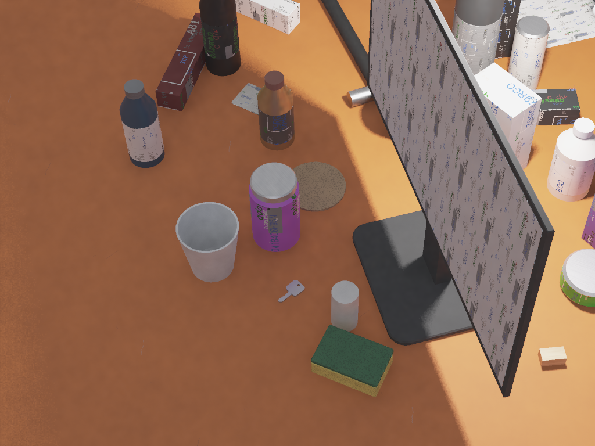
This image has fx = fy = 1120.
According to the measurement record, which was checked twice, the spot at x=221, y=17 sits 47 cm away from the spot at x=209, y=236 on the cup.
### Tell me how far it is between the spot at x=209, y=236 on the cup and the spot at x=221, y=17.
47 cm.

